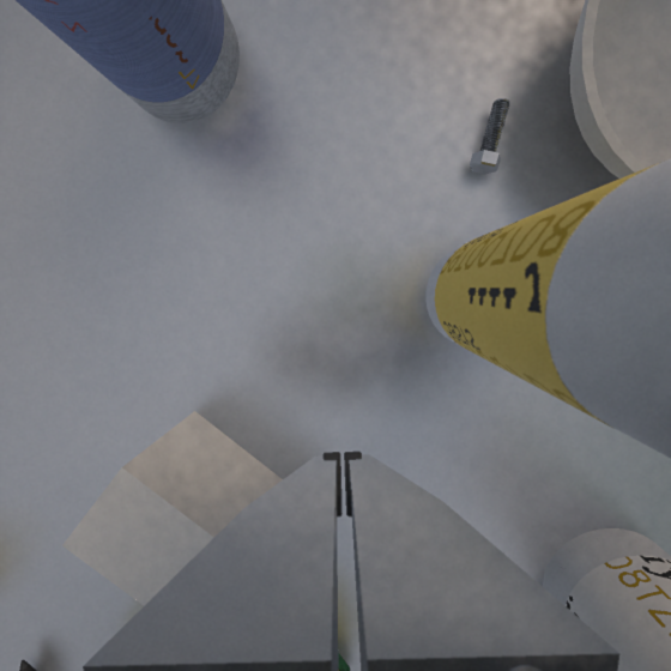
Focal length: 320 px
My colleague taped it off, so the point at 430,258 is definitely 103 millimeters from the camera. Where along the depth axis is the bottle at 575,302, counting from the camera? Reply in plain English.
It's 34 millimeters away.
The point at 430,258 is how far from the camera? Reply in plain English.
It's 103 millimeters.
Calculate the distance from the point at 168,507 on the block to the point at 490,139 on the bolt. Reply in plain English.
Straight line: 132 millimeters.
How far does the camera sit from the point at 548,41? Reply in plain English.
The depth is 93 millimeters.
